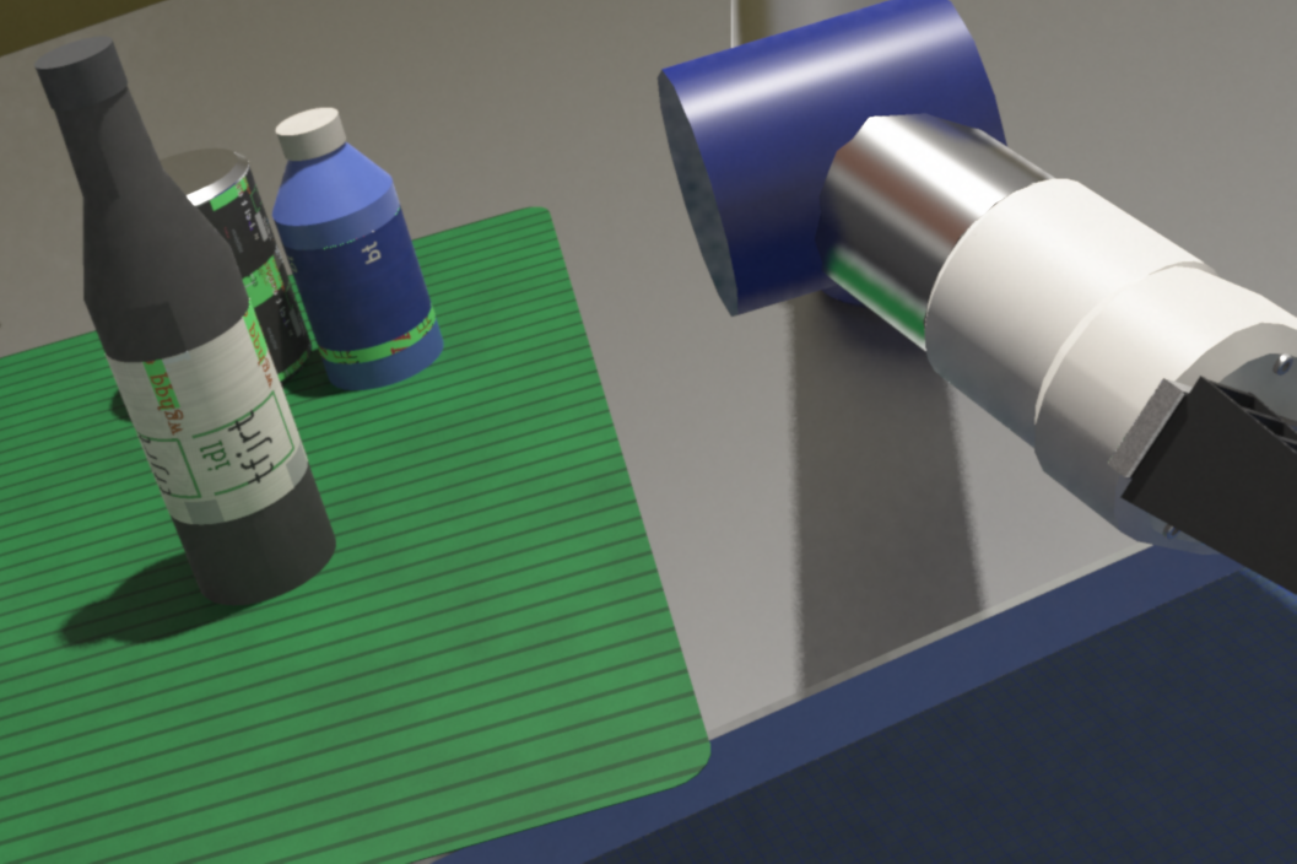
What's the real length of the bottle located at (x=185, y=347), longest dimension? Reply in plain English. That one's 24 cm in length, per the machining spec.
The span of the bottle located at (x=185, y=347) along its longest direction is 24 cm.
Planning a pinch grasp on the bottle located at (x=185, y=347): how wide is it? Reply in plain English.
The bottle located at (x=185, y=347) has a width of 6 cm.
